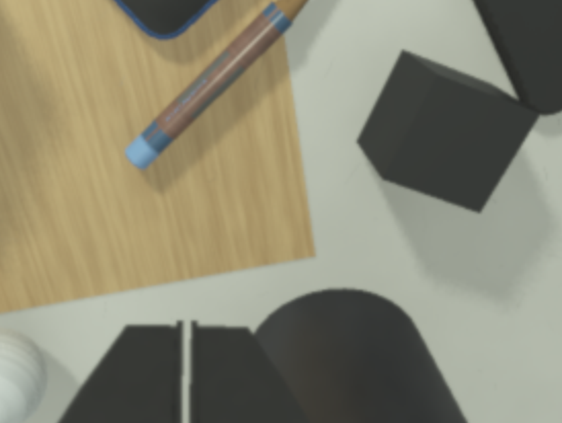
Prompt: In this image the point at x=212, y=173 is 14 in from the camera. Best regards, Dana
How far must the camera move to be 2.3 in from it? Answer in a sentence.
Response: It works out to 11.7 in.

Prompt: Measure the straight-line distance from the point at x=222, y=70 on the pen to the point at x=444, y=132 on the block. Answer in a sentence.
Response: The Euclidean distance from the point at x=222, y=70 on the pen to the point at x=444, y=132 on the block measures 4.2 in.

